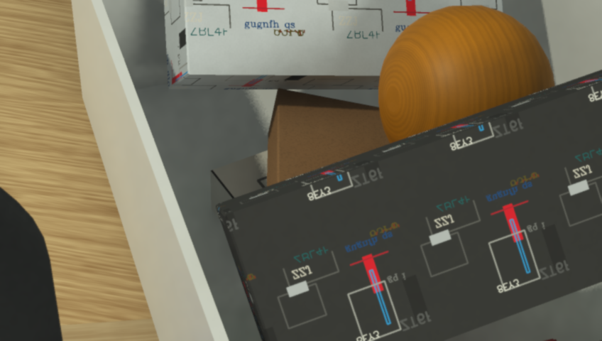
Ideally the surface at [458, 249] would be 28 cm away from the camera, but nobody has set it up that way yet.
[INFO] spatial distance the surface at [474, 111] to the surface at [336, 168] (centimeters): 8
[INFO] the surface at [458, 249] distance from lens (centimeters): 41.3
